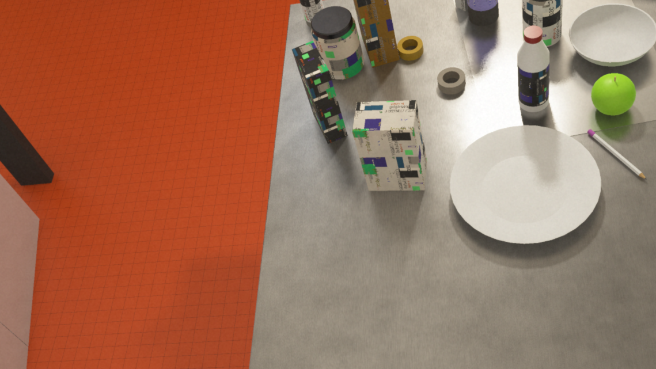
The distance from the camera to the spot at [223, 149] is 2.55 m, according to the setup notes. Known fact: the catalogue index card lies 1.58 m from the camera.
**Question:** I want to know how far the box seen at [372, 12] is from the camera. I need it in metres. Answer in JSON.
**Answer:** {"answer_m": 1.5}

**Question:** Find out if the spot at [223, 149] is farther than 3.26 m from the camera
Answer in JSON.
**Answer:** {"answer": false}

